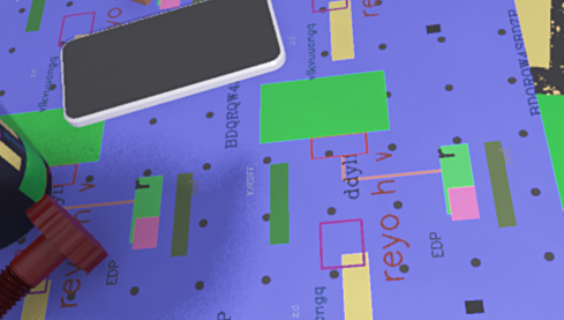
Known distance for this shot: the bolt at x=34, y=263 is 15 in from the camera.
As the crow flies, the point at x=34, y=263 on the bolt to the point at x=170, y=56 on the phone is 7.1 in.
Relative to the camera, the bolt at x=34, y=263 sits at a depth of 15 in.
